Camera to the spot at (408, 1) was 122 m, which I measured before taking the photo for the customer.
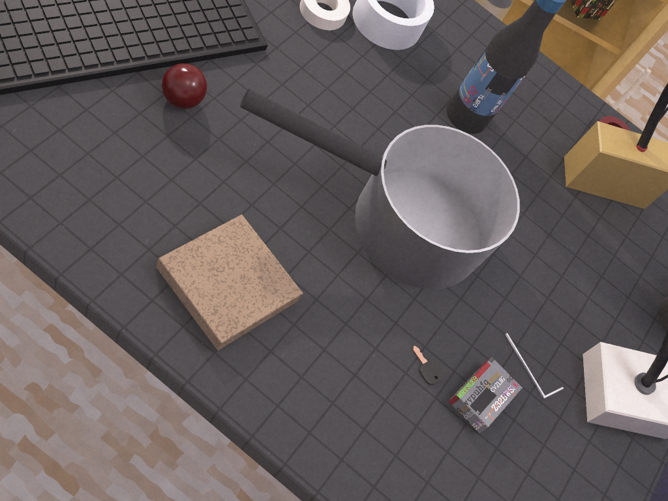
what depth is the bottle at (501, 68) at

106 cm, roughly.

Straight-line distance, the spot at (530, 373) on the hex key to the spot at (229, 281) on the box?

I'd say 36 cm.

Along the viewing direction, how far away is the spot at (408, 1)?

It looks closer to 122 cm, so I'd double-check that 122 m.

